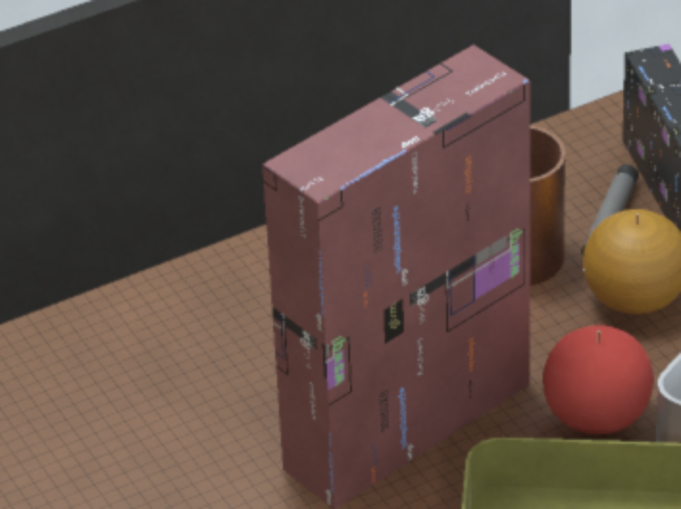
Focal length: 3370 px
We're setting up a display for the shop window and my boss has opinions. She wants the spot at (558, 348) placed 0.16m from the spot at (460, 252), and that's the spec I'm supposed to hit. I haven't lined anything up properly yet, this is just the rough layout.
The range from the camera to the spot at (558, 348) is 2.47m.
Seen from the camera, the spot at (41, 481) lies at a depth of 2.48m.
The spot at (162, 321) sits 2.61m from the camera.
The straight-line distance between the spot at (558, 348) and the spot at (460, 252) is 0.13m.
